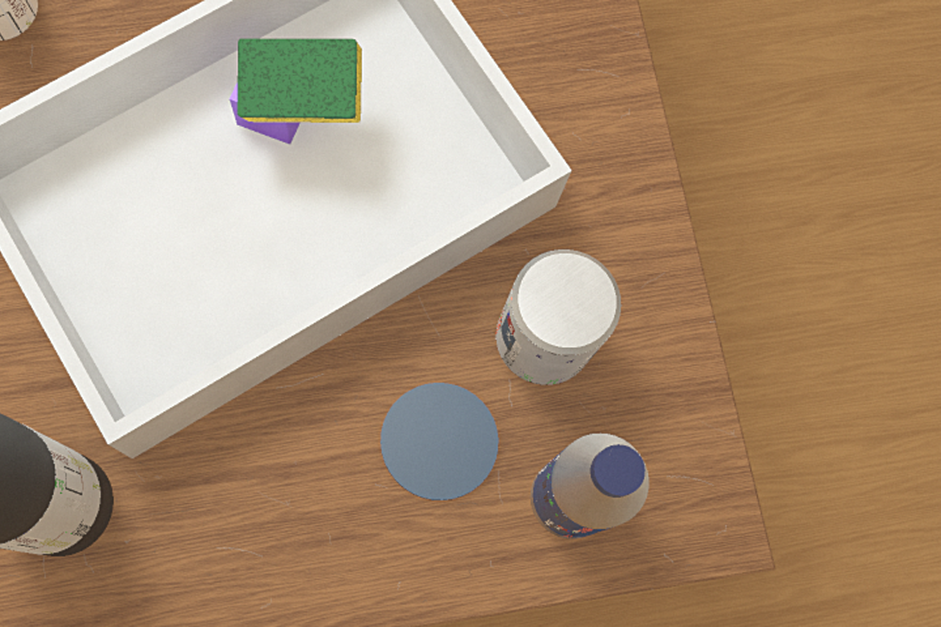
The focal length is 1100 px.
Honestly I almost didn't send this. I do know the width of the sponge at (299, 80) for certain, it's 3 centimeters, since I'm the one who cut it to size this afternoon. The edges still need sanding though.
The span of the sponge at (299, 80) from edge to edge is 3 centimeters.
